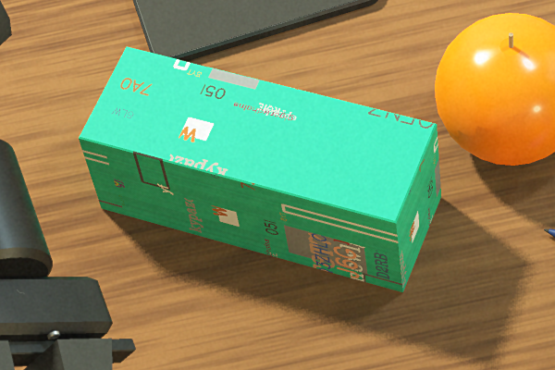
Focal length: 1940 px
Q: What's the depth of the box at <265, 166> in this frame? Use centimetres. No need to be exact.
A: 101 centimeters.
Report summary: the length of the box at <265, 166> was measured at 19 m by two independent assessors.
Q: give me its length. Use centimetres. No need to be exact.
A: About 19 centimeters, going by the photo. Is 19 m a typo?
